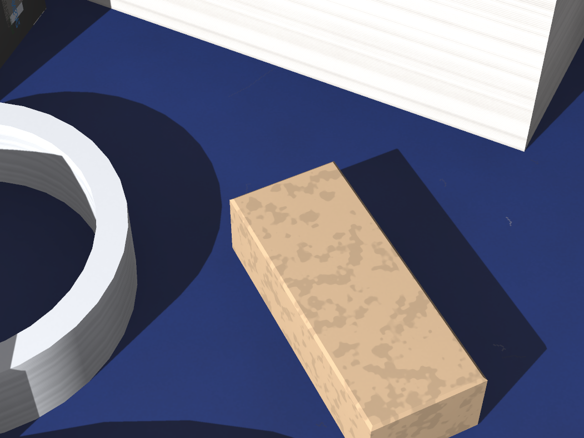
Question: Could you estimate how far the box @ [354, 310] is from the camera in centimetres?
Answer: 29.3

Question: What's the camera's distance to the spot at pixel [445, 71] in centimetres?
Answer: 34.7

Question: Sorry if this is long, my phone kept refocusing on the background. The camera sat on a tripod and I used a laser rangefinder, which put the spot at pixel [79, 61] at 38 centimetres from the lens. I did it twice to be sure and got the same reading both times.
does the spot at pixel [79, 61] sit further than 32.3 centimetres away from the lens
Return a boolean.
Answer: true

